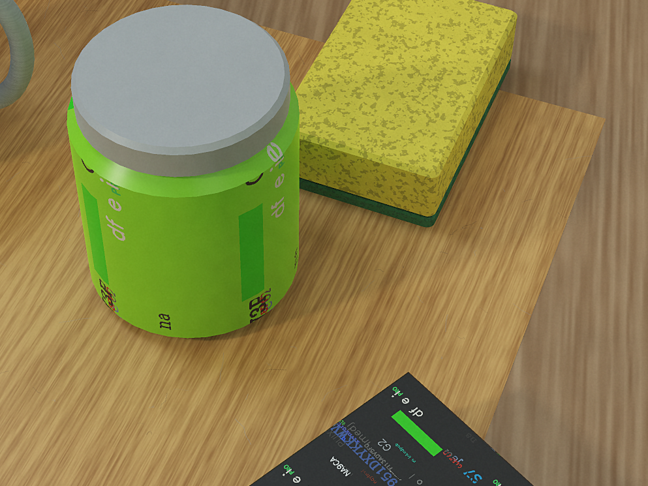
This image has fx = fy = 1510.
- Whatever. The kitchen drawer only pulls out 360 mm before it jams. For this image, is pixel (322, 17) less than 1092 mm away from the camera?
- Yep
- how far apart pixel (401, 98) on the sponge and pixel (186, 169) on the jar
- Approximately 149 mm
